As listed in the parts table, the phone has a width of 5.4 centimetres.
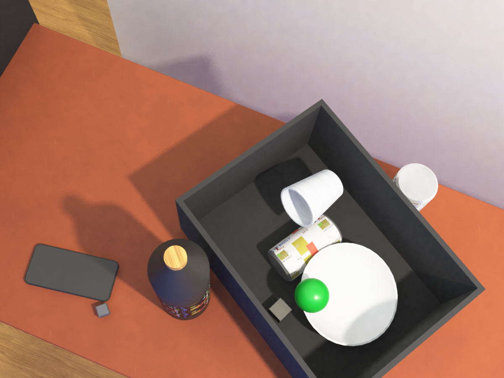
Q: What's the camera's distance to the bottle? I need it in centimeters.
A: ~63.1 centimetres
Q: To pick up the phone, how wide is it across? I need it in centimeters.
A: 5.4 centimetres
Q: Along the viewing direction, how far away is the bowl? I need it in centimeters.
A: ~83.3 centimetres
